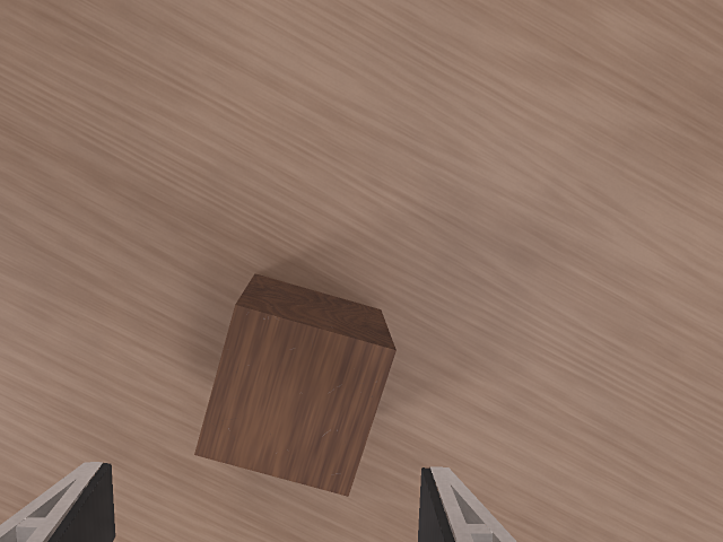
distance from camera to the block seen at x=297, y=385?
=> 16.4 cm
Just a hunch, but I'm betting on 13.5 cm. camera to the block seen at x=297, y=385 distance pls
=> 16.4 cm
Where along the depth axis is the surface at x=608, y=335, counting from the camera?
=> 21.6 cm
